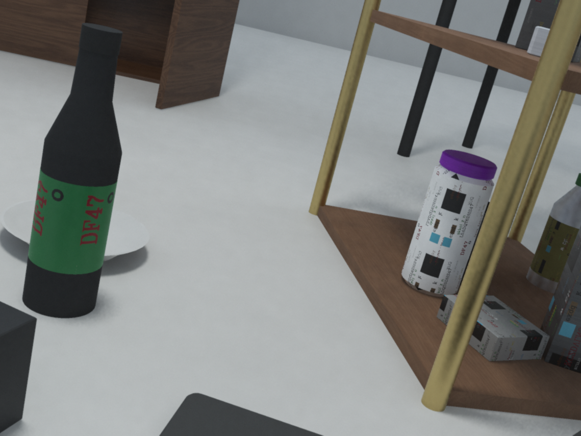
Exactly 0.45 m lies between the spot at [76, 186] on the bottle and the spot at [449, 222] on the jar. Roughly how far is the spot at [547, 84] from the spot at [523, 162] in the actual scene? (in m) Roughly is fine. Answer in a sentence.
A string stretched from the spot at [547, 84] to the spot at [523, 162] would measure 0.07 m.

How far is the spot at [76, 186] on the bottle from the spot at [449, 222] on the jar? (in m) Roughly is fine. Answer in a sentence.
Going straight from the spot at [76, 186] on the bottle to the spot at [449, 222] on the jar covers 0.45 m.

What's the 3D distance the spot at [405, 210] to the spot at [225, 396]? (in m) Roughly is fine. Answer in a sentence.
Measured point to point, the spot at [405, 210] and the spot at [225, 396] are 0.77 m apart.

